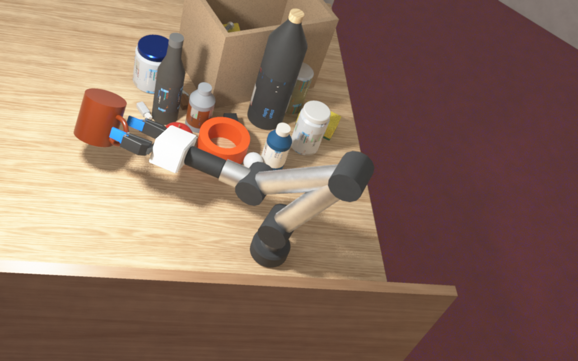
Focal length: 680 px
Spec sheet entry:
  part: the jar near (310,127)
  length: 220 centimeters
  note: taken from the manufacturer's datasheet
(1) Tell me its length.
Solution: Roughly 13 centimeters. The 220 centimeters figure must have the wrong number or unit.
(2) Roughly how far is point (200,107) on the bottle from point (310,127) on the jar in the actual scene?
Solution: 25 centimeters.
